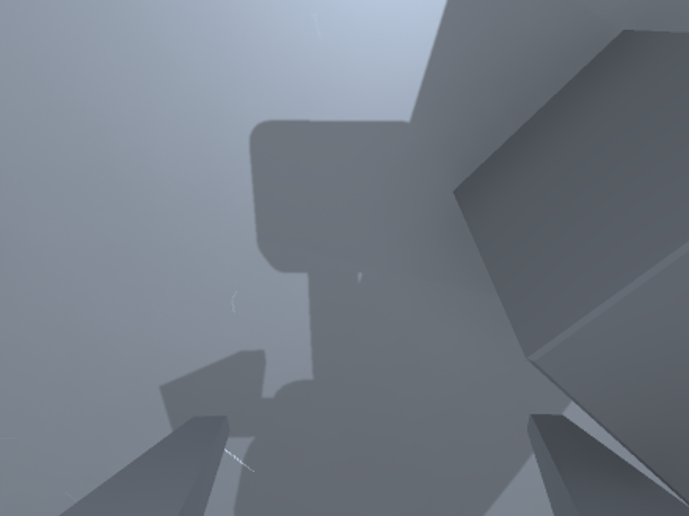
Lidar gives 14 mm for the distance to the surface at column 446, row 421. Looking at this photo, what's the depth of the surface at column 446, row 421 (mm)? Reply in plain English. I think there's been a mix-up: it looks like 203 mm, not 14 mm.
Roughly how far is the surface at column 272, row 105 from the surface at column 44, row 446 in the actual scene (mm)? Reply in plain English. My estimate is 187 mm.
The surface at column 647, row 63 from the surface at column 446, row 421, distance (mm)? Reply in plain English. Somewhere around 151 mm.
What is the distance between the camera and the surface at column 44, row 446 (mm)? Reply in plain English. Around 222 mm.
